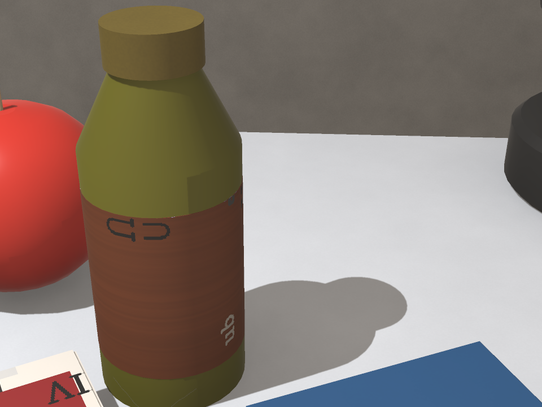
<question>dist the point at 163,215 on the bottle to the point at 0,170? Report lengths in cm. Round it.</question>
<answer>9 cm</answer>
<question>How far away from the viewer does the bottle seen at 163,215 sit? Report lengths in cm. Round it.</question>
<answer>23 cm</answer>
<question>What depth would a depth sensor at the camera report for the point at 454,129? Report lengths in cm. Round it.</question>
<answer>60 cm</answer>
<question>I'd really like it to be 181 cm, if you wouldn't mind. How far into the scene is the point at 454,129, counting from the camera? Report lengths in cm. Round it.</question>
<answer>60 cm</answer>
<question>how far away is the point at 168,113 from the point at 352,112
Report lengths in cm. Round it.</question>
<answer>38 cm</answer>
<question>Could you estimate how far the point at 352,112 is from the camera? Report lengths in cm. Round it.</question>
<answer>59 cm</answer>
